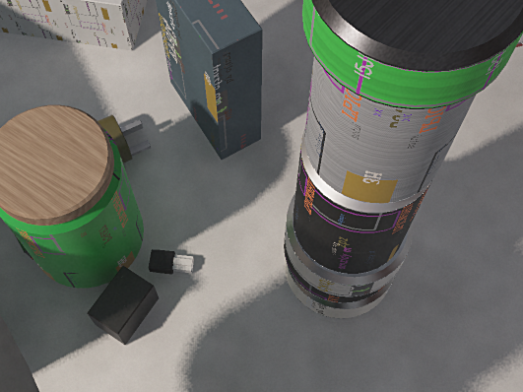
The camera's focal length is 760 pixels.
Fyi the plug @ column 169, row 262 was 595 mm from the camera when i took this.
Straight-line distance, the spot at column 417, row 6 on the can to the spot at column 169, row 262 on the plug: 370 mm.
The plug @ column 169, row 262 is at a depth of 595 mm.
